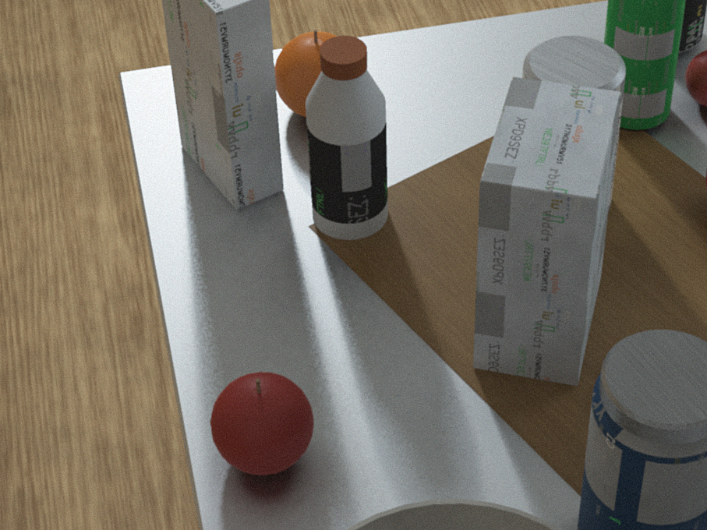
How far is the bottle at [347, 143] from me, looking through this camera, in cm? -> 103.5
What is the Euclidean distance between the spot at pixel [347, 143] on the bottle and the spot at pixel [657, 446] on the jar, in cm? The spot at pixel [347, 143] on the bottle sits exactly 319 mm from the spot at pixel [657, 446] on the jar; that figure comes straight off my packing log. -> 31.9
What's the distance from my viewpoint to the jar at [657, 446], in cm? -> 77.8
